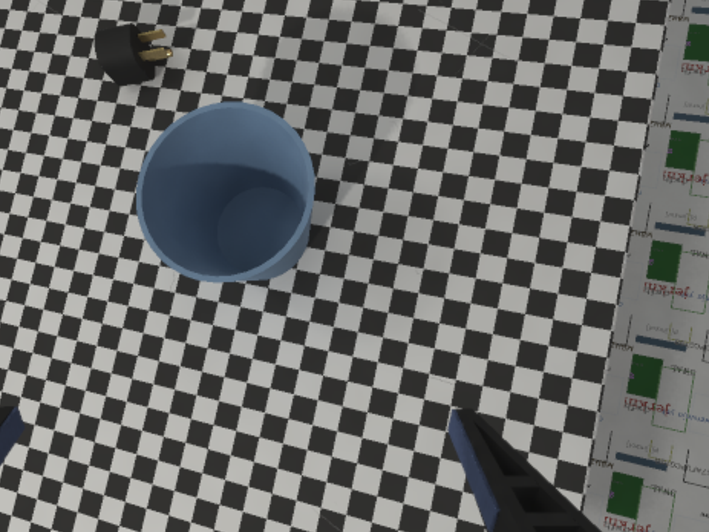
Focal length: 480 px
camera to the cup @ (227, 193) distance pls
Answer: roughly 0.3 metres
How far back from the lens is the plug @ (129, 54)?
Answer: roughly 0.297 metres
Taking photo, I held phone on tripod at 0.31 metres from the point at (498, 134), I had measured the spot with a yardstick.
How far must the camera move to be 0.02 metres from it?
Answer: 0.29 metres
